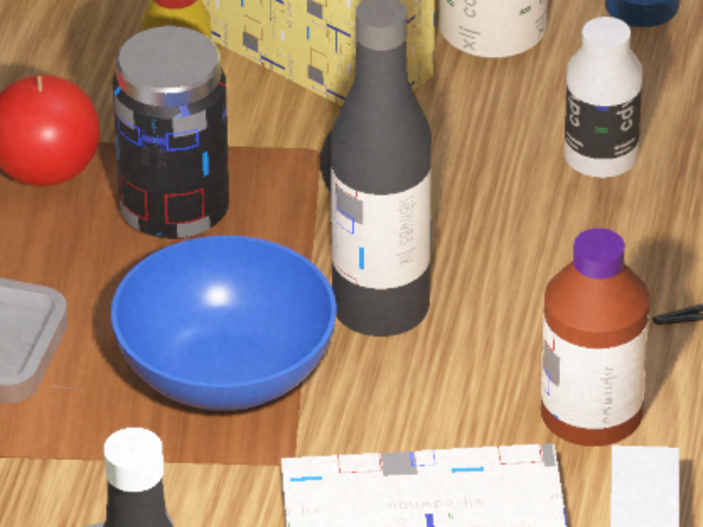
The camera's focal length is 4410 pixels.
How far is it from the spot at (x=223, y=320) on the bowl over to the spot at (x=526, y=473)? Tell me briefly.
It's about 0.24 metres.
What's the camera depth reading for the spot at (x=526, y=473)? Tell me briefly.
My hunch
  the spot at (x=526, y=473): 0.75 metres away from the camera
The camera is 2.58 metres from the spot at (x=526, y=473).
